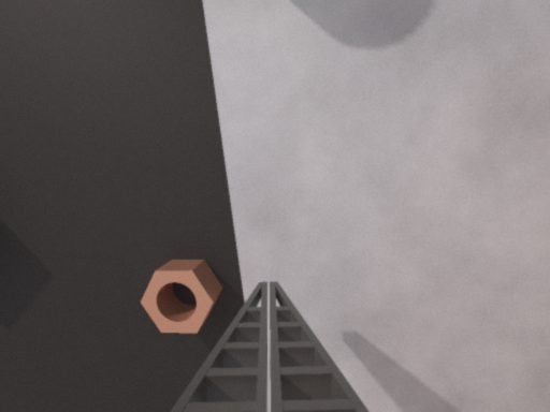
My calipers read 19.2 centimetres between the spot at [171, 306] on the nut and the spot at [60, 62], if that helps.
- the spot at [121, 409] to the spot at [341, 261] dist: 22 centimetres.
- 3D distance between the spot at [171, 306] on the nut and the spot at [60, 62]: 19.2 centimetres.
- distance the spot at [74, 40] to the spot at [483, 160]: 29.1 centimetres.
